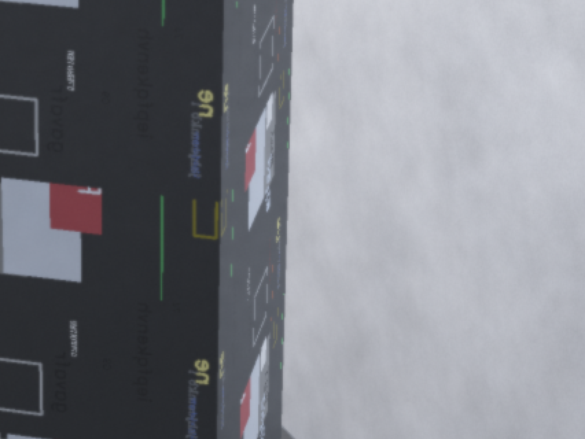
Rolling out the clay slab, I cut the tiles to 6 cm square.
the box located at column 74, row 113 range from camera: 50 cm
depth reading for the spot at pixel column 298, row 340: 111 cm
